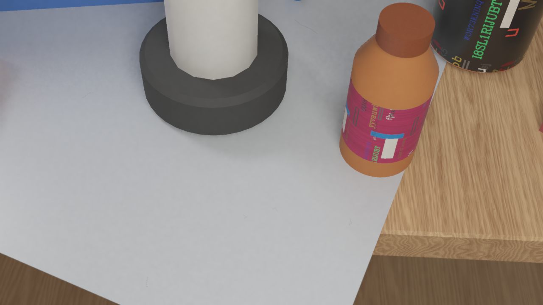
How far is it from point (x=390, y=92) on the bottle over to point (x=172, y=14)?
137 millimetres
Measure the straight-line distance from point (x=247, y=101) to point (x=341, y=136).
65 millimetres
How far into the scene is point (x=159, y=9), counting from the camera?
530 millimetres
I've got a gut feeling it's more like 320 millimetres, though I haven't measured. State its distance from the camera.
530 millimetres
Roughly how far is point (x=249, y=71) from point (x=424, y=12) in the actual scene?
123 millimetres
